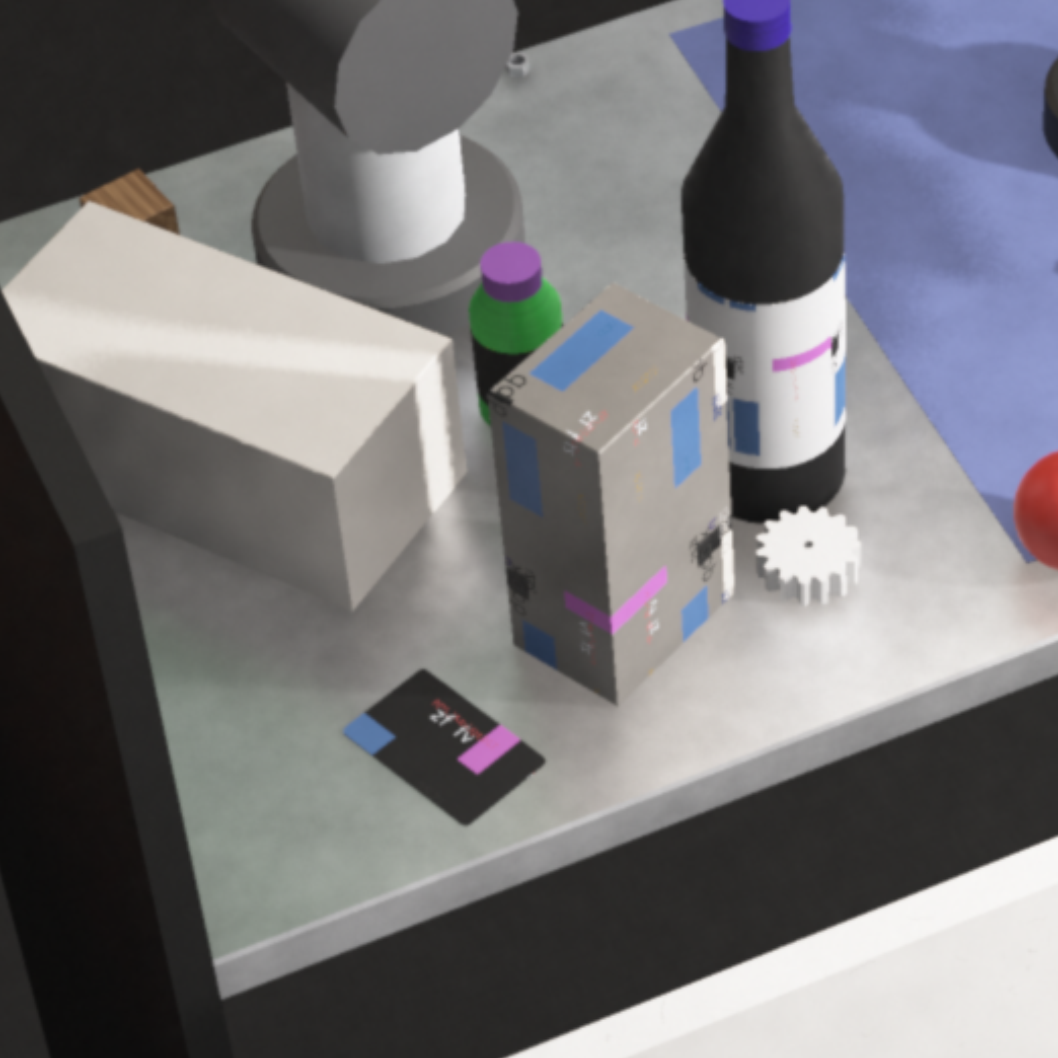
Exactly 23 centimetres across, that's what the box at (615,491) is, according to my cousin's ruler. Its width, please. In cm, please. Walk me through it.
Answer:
Real size ≈ 23.0 cm (from the question)
So the width is 23.0 cm.
